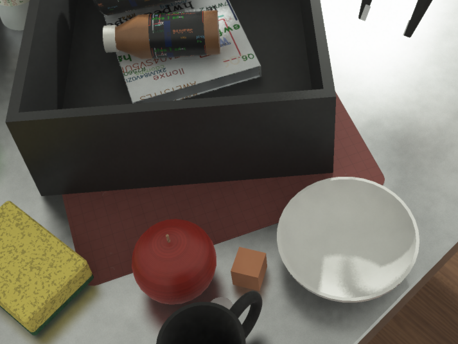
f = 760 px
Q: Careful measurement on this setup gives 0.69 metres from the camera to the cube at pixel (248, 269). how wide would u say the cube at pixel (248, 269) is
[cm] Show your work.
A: Depth ≈ 69.0 cm (as stated)
Endpoints: (233, 264), (264, 272)
Size in the image = √((264 - 233)² + (272 - 264)²) = 32 px
Physical size = depth × size in the image / focal length = 69.0 × 32 / 760 = 2.9 cm
